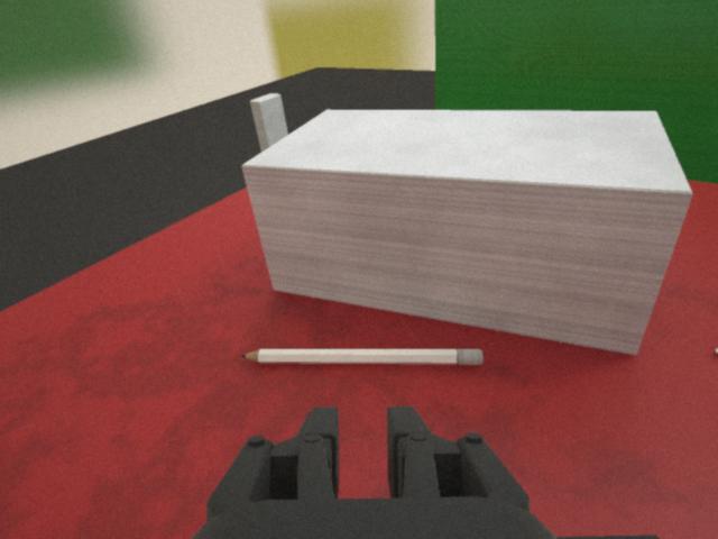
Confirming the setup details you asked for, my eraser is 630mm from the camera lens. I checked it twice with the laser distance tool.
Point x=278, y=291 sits 300mm from the camera.
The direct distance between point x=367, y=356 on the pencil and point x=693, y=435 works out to 145mm.
